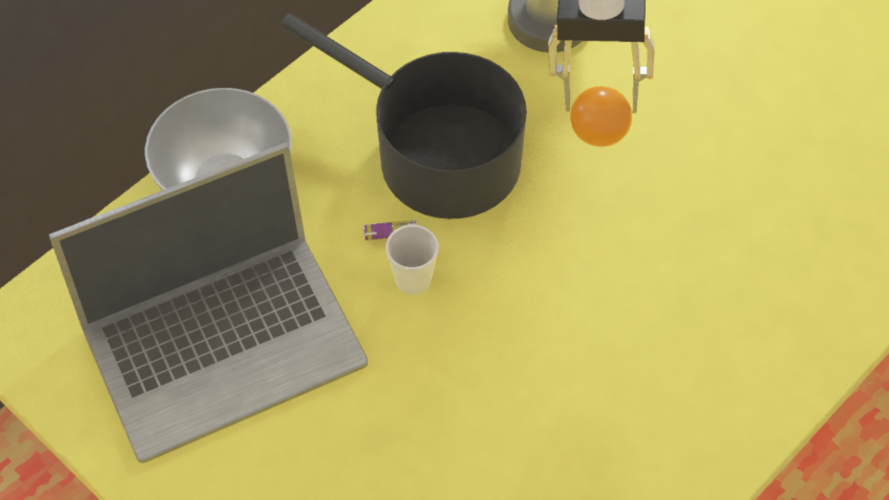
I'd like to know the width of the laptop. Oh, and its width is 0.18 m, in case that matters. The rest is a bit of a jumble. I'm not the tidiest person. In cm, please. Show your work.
True size ≈ 18.0 cm (as stated)
No estimate is needed, so the answer is 18.0 cm.
